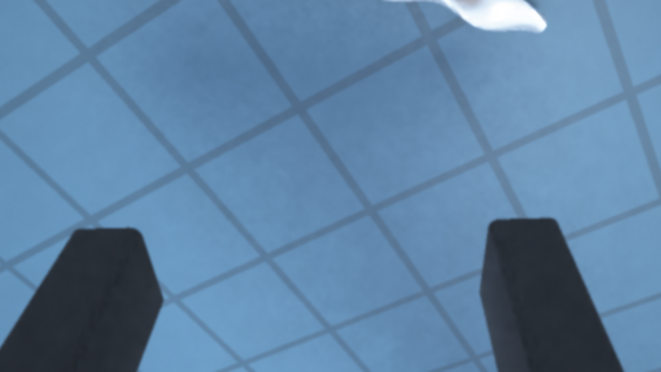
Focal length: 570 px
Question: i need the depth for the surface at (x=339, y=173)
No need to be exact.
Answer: 0.22 m.

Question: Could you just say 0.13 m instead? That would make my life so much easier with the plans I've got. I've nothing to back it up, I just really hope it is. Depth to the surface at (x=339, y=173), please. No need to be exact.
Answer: 0.22 m.

